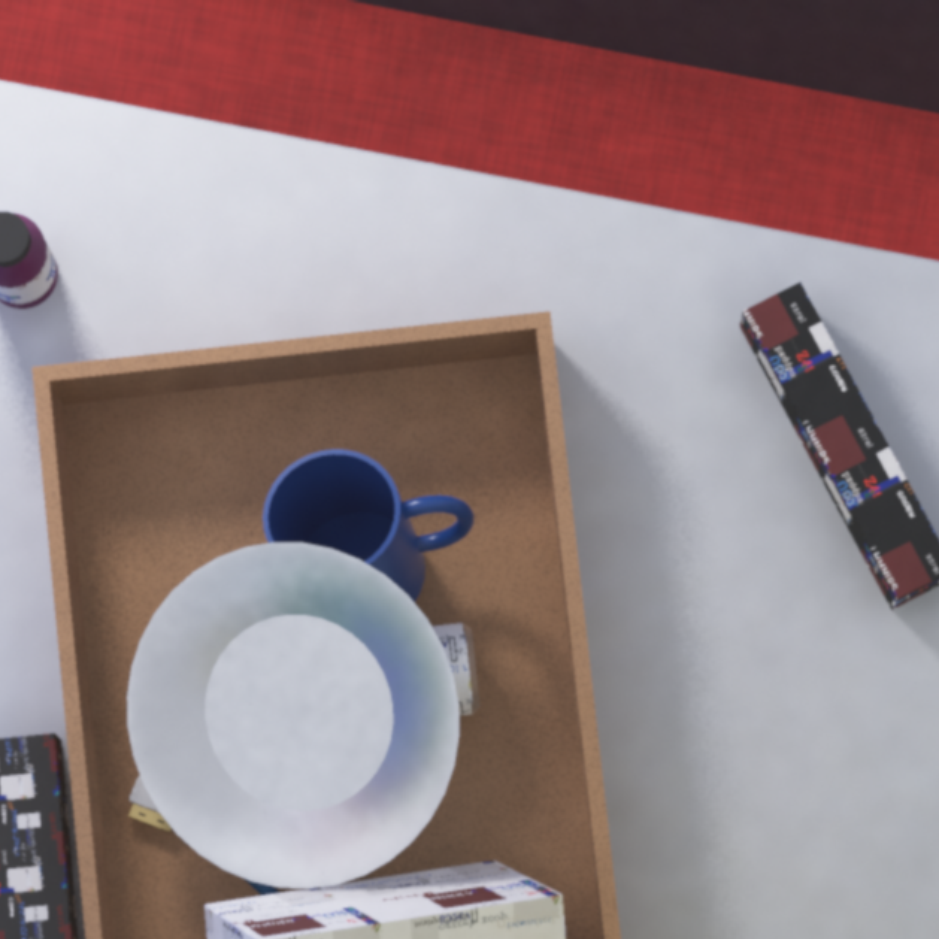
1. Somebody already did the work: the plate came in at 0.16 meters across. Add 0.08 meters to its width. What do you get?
0.24 meters
